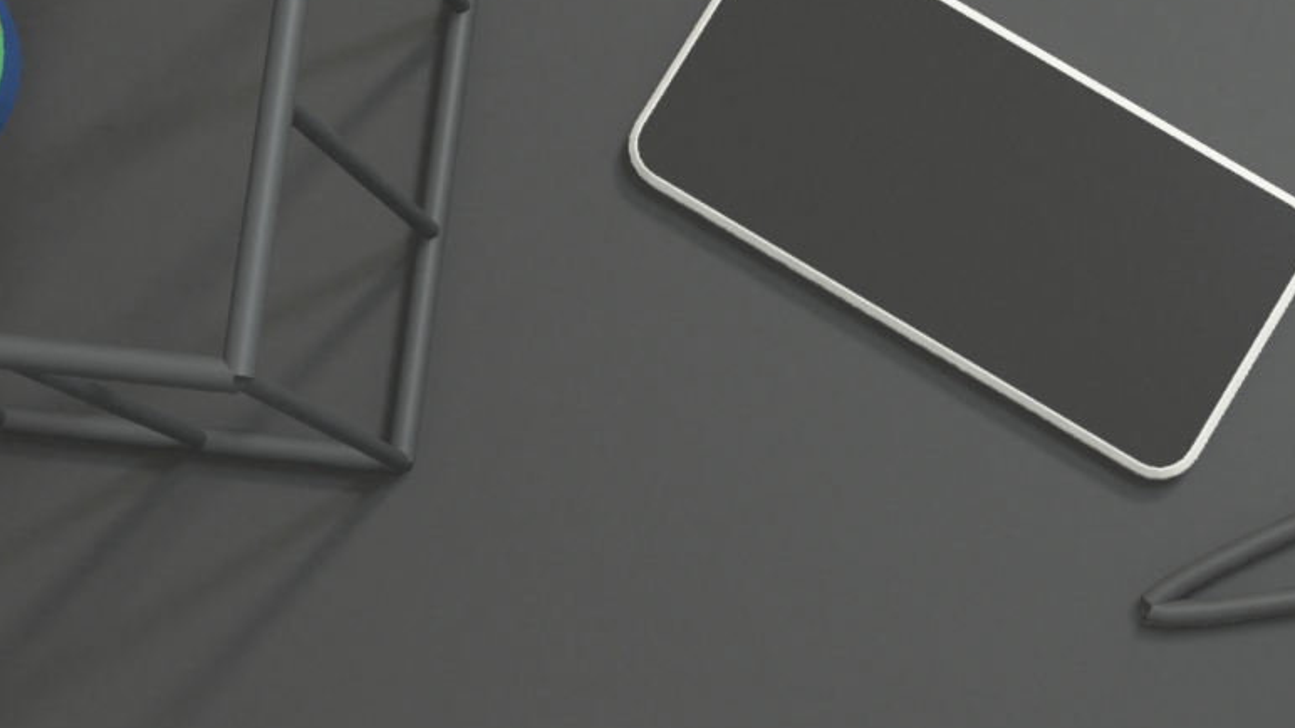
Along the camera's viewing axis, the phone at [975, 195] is 90 centimeters out.
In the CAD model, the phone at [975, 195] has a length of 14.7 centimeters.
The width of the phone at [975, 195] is 7.1 centimeters.
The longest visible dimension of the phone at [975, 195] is 14.7 centimeters.
